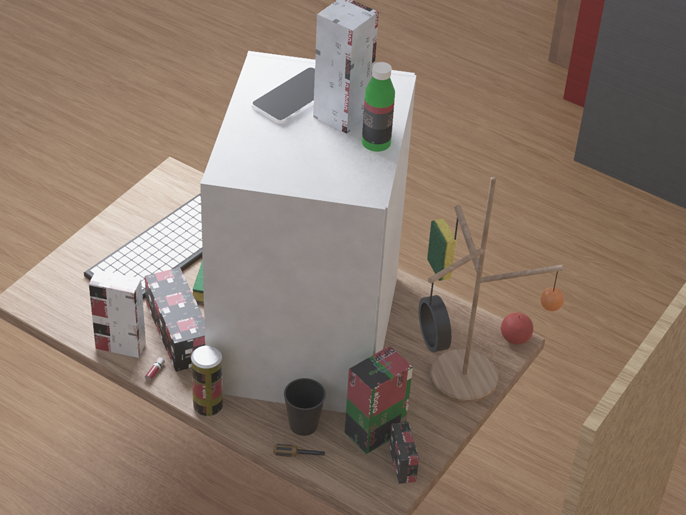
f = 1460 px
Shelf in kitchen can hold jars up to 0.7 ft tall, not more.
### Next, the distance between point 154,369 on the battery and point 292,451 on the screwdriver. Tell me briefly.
approx 1 ft

